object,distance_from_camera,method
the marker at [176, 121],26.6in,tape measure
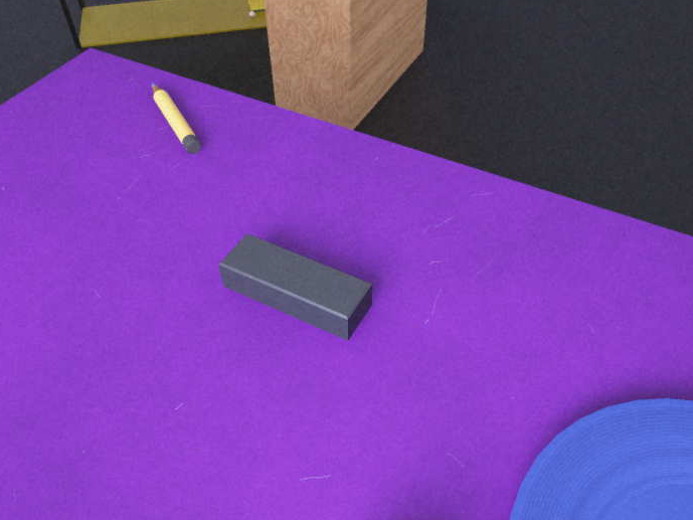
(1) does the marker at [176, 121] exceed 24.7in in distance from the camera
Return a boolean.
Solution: True
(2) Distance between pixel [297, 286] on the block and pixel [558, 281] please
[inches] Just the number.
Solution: 8.7
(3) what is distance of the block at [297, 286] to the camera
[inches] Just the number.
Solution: 19.7
